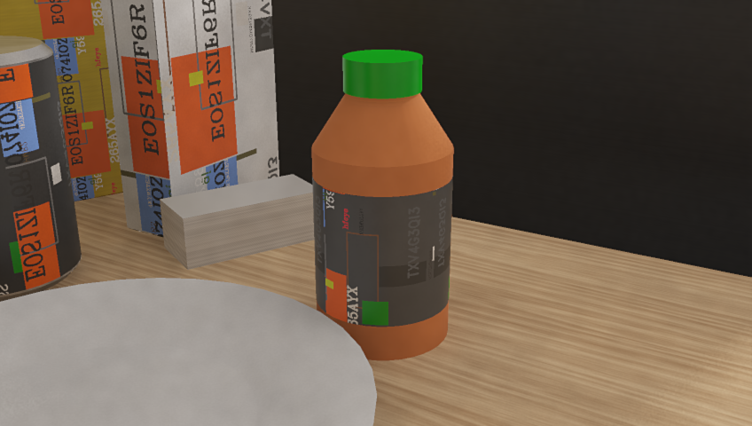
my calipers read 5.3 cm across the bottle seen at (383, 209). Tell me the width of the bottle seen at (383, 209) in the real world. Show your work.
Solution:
Actual size = 5.3 cm, as given
There's nothing to calculate: the width is 5.3 cm.
